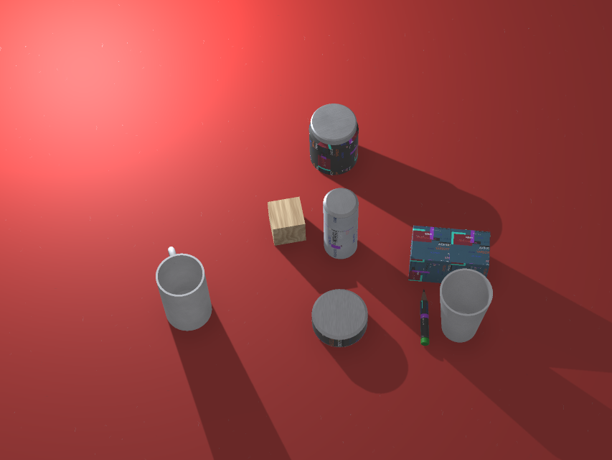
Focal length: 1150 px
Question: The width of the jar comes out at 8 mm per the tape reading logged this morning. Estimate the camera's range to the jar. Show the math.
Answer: 8 mm can't be right, so I'll go by the picture.
Physical size ≈ 7.8 cm
Endpoints: (309, 139), (358, 139)
Size in the image = 358 − 309 = 49 px
Distance from the camera = focal length × physical size ÷ size in the image = 1150 × 7.8 ÷ 49 = 183.1 cm
